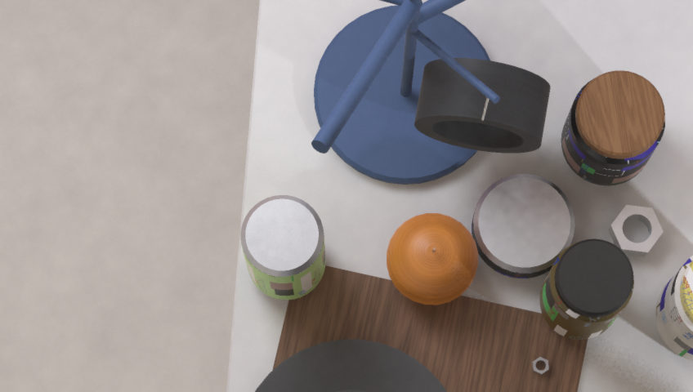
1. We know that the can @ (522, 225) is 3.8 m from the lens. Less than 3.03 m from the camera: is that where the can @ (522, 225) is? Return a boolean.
False
